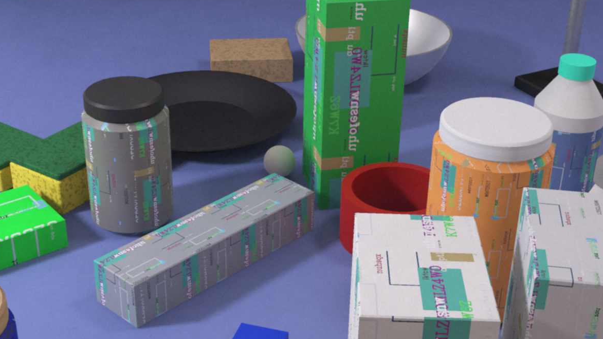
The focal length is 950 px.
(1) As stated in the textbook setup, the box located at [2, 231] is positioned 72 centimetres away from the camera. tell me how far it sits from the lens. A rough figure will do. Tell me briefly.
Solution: Measured from the camera, the box located at [2, 231] is 72 centimetres away.
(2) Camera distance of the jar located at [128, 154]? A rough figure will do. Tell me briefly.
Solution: Seen from the camera, the jar located at [128, 154] lies at a depth of 73 centimetres.
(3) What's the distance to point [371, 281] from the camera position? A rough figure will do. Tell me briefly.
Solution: The distance from the camera to point [371, 281] is 47 centimetres.
